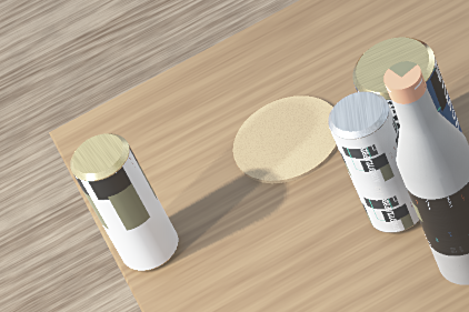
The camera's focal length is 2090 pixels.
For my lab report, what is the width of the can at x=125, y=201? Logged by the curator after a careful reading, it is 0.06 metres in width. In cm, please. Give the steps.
Physical size = 6.0 cm (your figure)
So the width is 6.0 cm.
